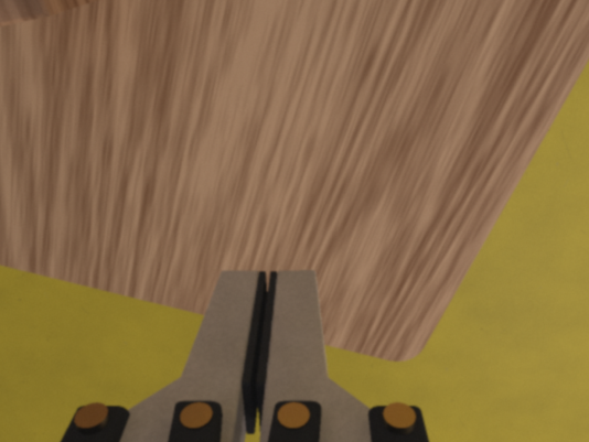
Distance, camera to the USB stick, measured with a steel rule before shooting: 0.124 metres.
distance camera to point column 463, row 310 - 0.249 metres.
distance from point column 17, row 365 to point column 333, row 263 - 0.178 metres.
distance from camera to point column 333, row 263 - 0.238 metres.
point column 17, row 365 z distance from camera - 0.277 metres.
